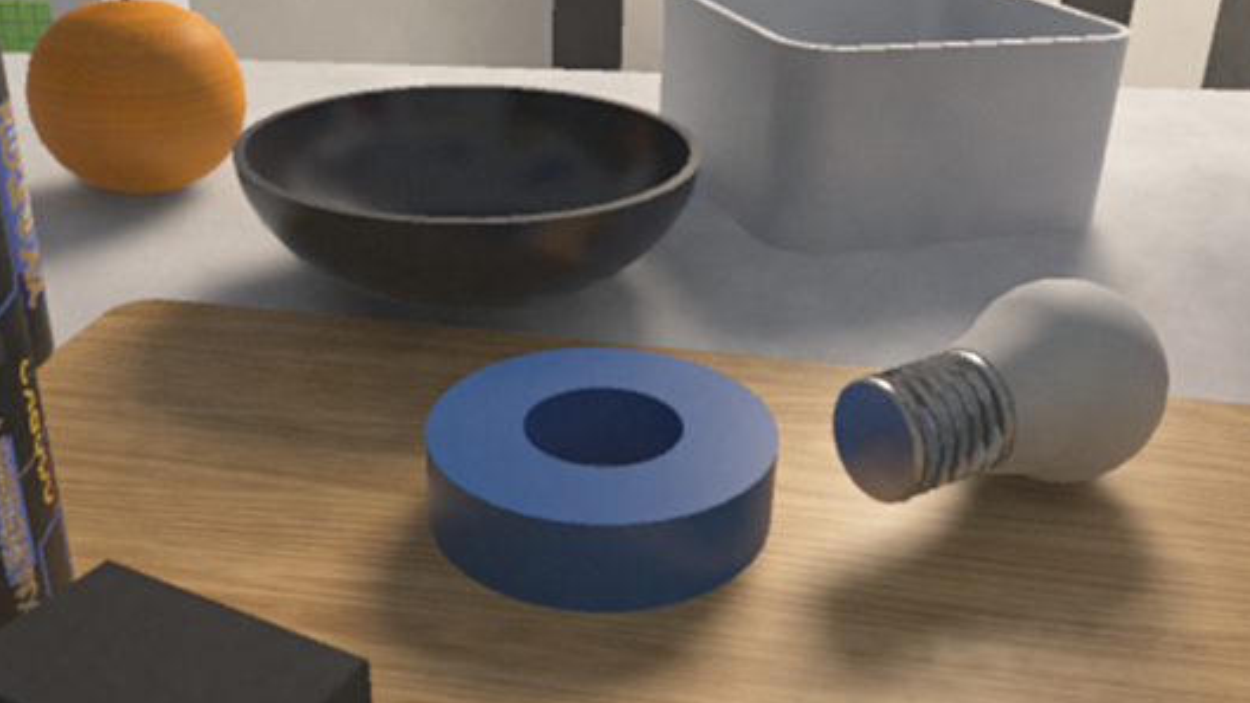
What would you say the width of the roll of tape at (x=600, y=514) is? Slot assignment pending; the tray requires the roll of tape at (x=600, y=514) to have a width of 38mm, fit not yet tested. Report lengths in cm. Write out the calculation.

Depth: about 23.7 cm
Edge pixels: (427, 480), (772, 480)
Apparent span = 772 - 427 = 345 px
Focal length: about 1270 px
Actual span = depth * apparent span / focal length = 23.7 * 345 / 1270 = 6.4 cm
